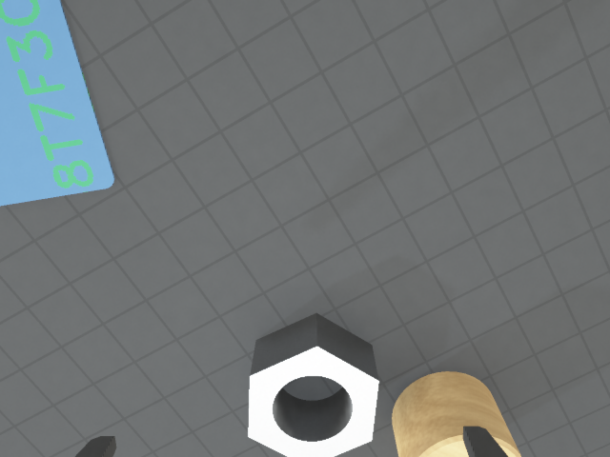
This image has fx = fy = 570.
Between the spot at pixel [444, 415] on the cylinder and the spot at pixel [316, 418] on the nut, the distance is 42mm.
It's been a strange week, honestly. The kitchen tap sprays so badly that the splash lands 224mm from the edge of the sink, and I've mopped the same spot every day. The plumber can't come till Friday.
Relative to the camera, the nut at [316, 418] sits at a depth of 188mm.
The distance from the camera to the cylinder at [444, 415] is 172mm.
